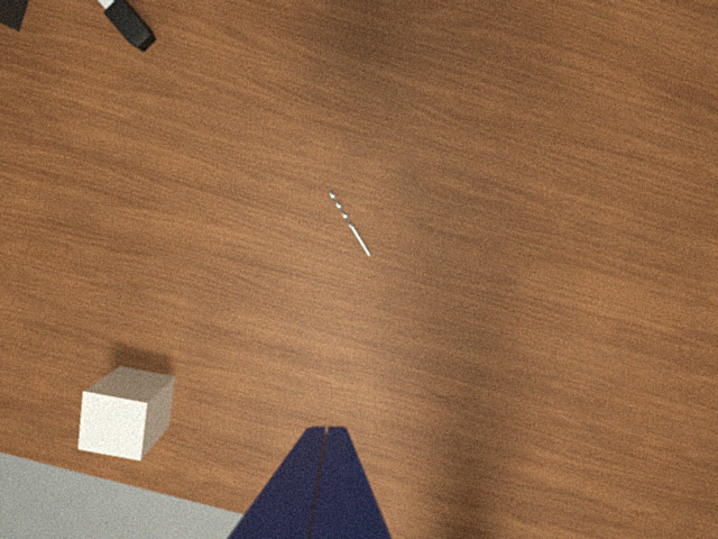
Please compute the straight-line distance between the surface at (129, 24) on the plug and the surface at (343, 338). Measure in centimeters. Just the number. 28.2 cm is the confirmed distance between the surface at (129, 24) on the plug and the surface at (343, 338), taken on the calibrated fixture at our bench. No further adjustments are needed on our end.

28.2

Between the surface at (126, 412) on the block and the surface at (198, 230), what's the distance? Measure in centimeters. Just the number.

14.7

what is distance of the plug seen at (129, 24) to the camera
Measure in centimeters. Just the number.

30

